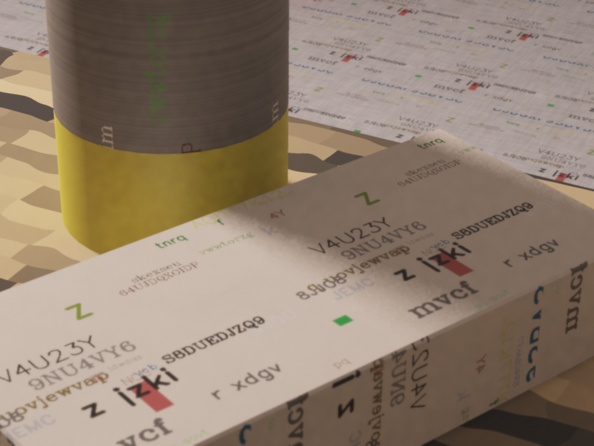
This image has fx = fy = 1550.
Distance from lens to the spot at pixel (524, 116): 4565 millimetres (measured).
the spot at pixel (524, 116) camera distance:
4565 millimetres
